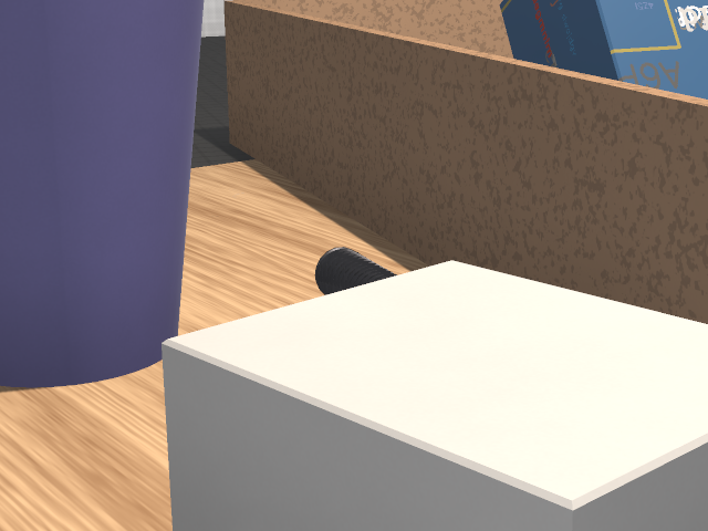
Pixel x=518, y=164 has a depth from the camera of 364mm.
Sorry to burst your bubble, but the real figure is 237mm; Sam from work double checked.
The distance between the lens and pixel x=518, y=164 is 237mm.
